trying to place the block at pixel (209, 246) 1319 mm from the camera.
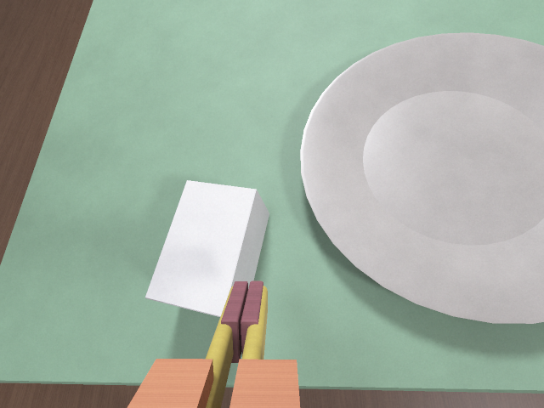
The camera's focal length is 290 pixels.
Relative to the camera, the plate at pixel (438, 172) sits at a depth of 240 mm.
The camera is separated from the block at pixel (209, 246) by 200 mm.
